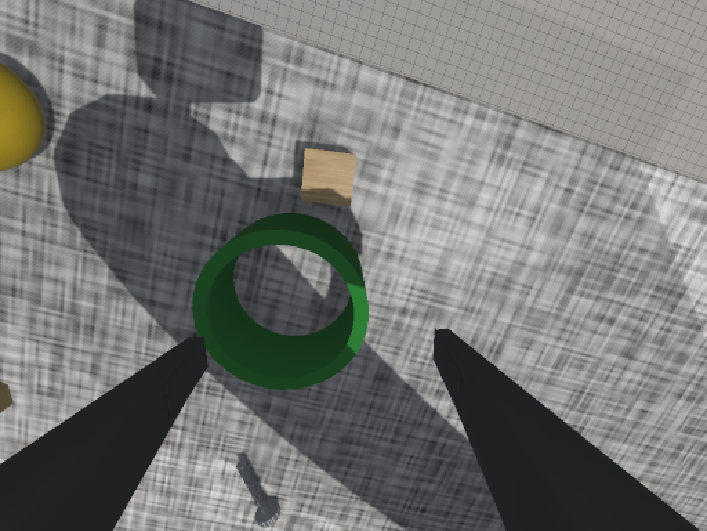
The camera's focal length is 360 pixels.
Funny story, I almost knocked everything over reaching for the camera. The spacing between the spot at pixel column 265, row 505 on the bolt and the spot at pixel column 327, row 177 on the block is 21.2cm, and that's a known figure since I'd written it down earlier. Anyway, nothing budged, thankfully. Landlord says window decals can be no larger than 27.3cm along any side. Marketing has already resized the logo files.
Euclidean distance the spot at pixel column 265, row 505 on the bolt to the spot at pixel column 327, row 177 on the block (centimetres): 21.2
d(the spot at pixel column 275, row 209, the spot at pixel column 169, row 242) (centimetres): 5.9
